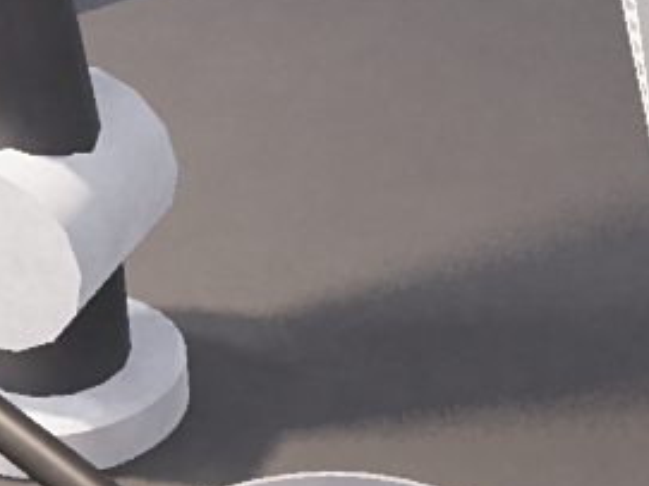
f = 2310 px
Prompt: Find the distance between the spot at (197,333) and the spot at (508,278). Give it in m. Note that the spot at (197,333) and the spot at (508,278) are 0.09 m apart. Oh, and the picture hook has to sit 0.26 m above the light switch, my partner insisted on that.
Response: 0.09

